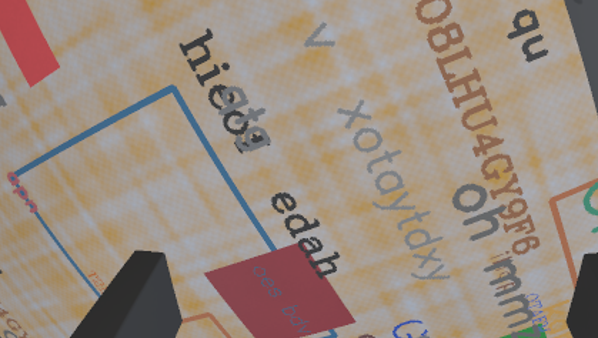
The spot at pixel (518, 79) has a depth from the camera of 105 millimetres.
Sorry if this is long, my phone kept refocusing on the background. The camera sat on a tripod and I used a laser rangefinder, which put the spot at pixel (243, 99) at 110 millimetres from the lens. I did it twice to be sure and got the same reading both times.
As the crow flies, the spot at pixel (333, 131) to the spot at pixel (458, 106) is 28 millimetres.
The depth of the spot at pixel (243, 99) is 110 millimetres.
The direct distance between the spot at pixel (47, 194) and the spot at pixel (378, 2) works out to 104 millimetres.
